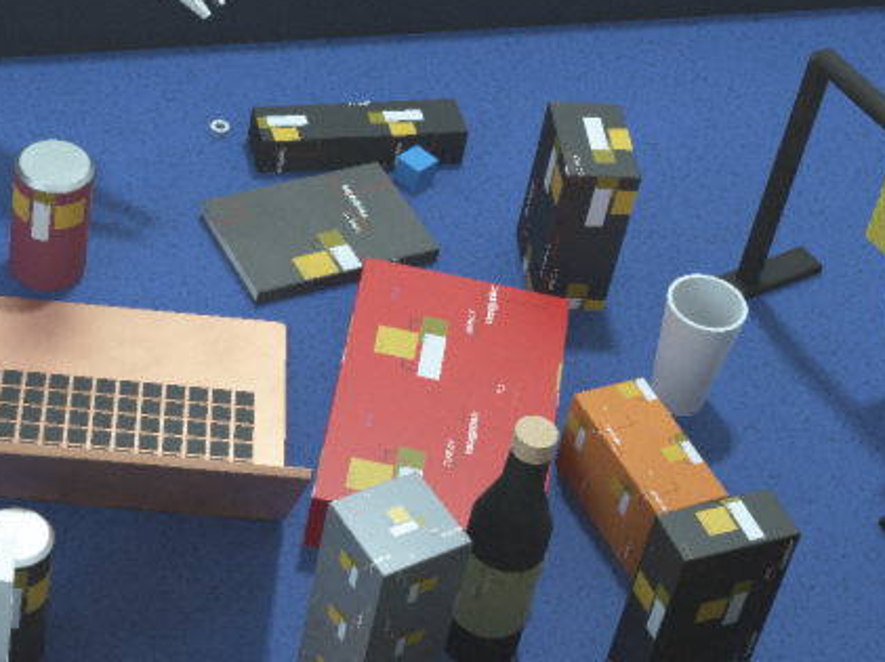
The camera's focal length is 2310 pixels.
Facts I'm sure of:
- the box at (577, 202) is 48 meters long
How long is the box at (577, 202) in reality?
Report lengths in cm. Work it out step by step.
48 meters can't be right, so I'll go by the picture.
Distance: about 201.5 cm
Edge pixels: (555, 295), (603, 103)
Span in pixels = sqrt((603 - 555)^2 + (295 - 103)^2) = 198 px
Actual span = distance * span in pixels / focal length = 201.5 * 198 / 2310 = 17.3 cm
